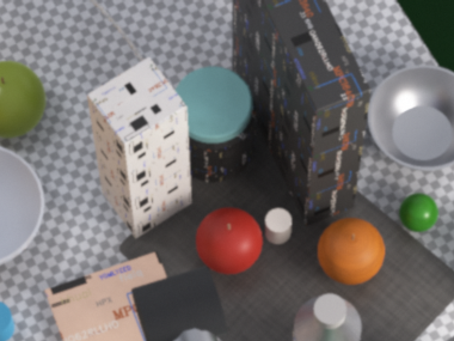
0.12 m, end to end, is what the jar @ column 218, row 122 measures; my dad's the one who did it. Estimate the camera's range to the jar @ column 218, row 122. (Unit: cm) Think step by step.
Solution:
Physical span ≈ 12.0 cm, as given
Edges: (210, 67), (229, 178)
Apparent span = √((229 - 210)² + (178 - 67)²) = 113 px
Focal length ≈ 1930 px
Depth = focal length × physical span / apparent span = 1930 × 12.0 / 113 = 205.0 cm
